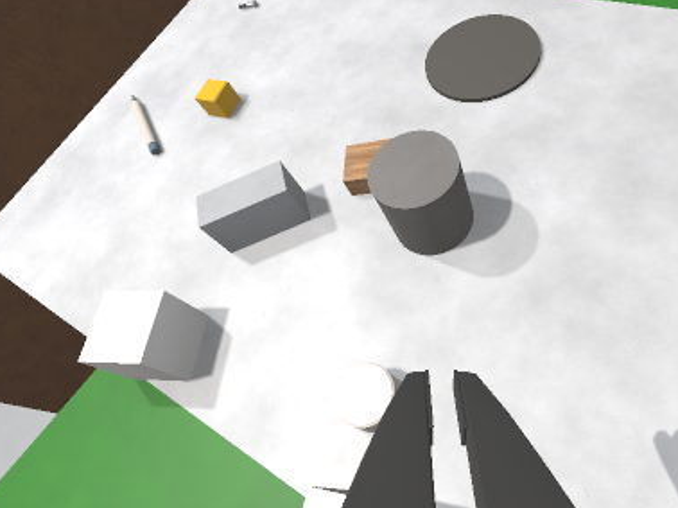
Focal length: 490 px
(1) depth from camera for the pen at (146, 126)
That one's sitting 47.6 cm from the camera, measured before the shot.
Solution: 47.6 cm
